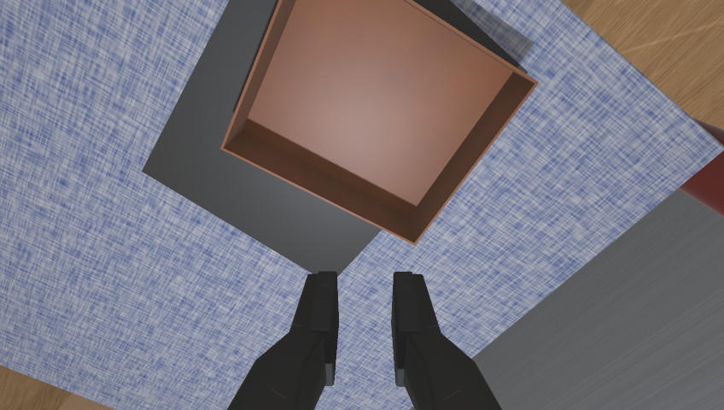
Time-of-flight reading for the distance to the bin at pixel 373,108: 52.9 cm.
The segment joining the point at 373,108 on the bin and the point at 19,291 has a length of 74.9 cm.
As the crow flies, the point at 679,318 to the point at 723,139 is 31.9 cm.
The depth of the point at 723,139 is 63.9 cm.
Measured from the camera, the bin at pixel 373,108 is 52.9 cm away.
